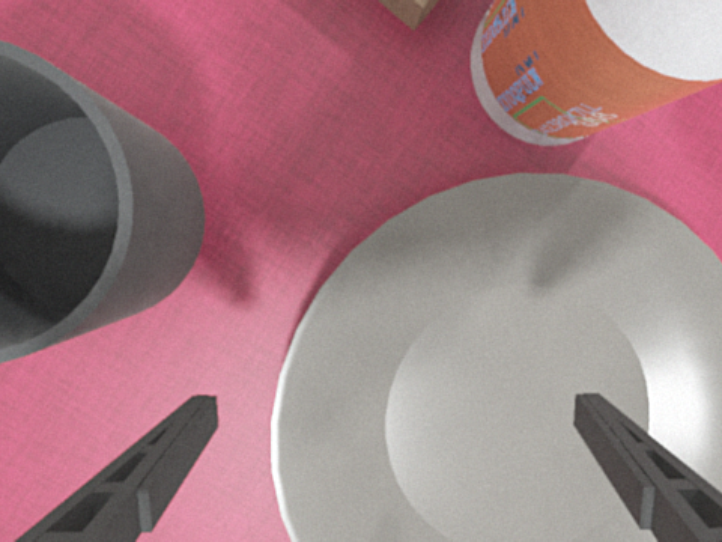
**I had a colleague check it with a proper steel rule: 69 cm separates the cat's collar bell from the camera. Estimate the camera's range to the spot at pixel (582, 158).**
21.6 cm

